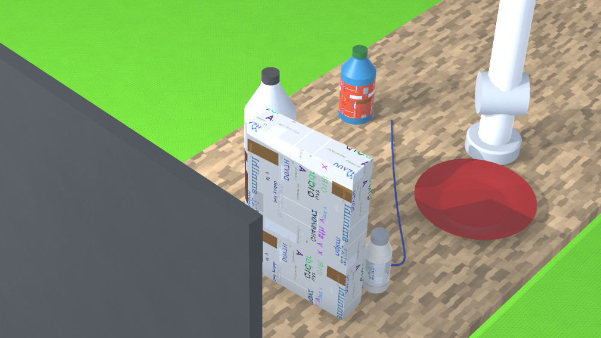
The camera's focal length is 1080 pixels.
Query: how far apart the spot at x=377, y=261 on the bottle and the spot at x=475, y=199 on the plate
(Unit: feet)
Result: 1
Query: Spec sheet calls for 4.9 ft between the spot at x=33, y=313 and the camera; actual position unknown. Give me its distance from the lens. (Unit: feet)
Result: 5.4
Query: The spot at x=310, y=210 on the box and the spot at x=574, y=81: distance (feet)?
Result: 2.9
